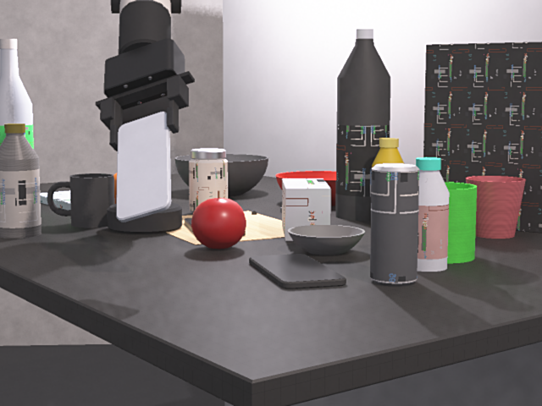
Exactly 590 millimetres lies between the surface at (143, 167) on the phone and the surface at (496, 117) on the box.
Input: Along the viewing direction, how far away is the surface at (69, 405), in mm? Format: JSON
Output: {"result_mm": 2998}
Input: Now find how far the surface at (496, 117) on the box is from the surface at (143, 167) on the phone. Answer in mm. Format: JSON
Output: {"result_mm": 590}
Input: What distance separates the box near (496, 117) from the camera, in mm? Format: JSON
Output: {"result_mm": 1391}
